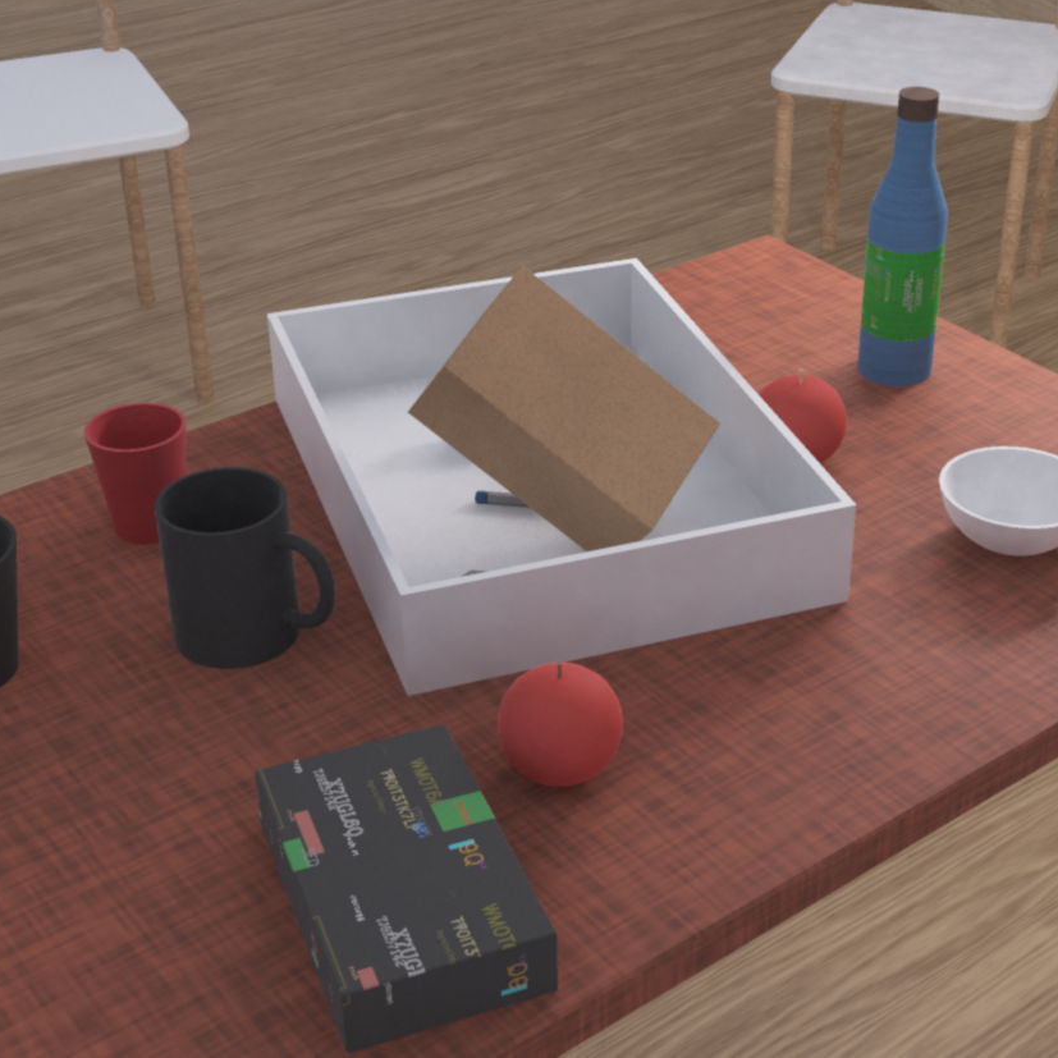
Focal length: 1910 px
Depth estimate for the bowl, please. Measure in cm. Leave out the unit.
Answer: 135.6
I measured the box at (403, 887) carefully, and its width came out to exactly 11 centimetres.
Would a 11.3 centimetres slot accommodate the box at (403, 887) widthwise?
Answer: yes
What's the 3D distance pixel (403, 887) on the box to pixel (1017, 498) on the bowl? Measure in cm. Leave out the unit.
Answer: 56.2
